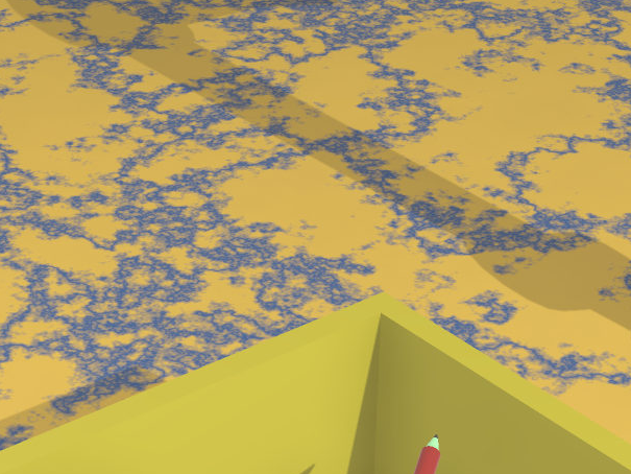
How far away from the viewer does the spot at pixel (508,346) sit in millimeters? 1004 millimeters, roughly.
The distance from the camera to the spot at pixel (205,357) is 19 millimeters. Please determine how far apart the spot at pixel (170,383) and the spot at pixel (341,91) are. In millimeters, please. My estimate is 585 millimeters.
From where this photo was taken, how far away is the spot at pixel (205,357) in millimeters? About 988 millimeters, going by the photo. Is 19 millimeters a typo?
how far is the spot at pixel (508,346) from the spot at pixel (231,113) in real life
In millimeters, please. Approximately 348 millimeters.
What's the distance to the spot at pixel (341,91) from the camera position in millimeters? It's about 1304 millimeters away.
